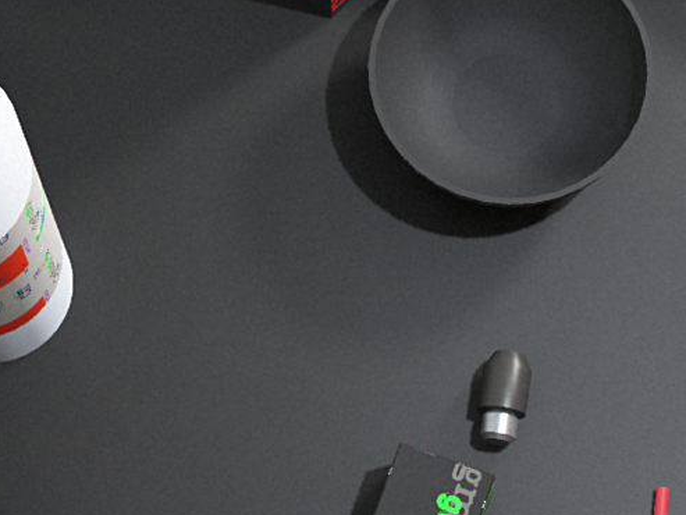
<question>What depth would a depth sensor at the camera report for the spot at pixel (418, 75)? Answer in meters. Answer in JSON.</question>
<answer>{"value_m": 1.23}</answer>
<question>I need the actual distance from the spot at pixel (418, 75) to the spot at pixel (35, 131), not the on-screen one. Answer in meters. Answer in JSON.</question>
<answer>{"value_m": 0.186}</answer>
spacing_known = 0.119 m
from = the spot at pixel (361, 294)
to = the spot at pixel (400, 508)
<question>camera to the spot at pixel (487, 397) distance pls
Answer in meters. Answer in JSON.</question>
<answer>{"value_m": 1.168}</answer>
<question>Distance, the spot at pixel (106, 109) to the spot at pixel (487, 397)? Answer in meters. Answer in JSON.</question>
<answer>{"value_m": 0.235}</answer>
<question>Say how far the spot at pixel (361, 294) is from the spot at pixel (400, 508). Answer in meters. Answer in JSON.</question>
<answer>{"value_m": 0.119}</answer>
